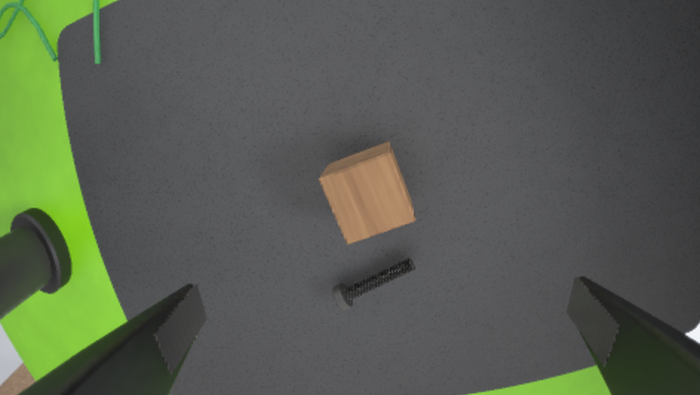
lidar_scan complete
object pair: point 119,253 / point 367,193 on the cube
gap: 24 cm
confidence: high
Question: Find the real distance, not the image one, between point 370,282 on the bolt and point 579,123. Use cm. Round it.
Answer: 19

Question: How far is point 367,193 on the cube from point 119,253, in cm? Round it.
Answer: 24

